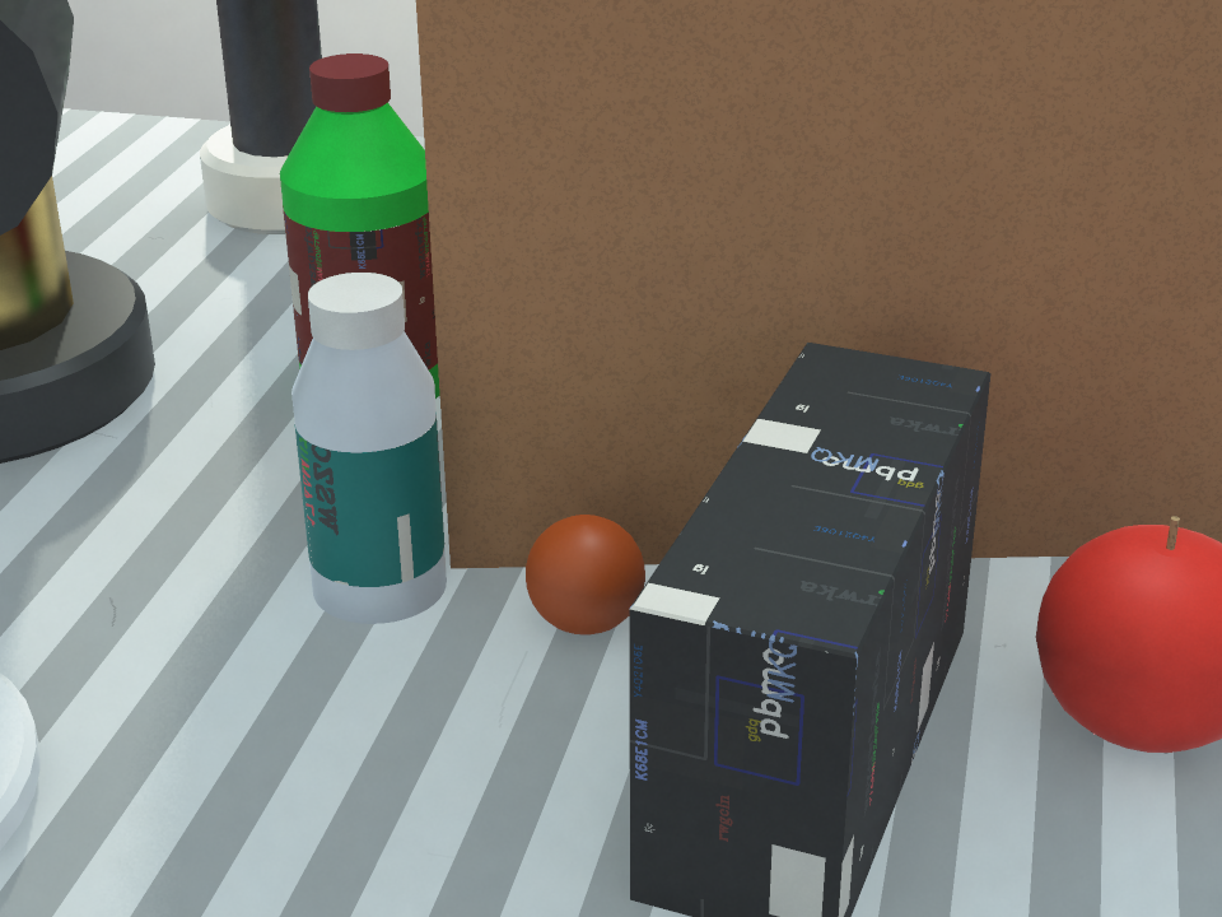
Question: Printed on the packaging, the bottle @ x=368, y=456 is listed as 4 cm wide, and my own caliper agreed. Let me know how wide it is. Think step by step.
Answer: Actual size = 4.0 cm (given)
Answer: 4.0 cm
